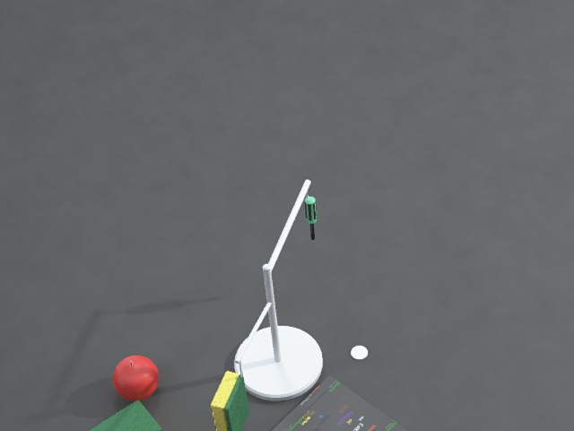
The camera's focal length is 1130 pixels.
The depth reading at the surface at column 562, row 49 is 2.12 meters.
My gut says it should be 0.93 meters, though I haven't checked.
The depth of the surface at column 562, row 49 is 2.12 meters.
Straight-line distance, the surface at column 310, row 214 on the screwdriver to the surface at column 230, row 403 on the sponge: 0.32 meters.
